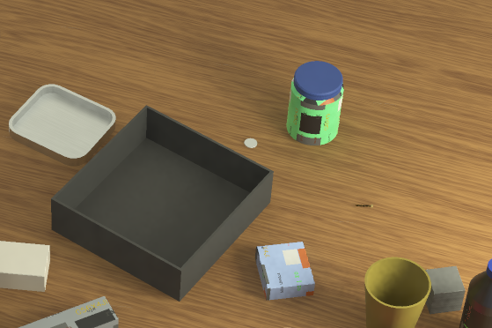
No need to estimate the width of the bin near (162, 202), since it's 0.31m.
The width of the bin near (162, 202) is 0.31m.
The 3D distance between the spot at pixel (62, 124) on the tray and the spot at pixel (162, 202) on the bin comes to 0.28m.
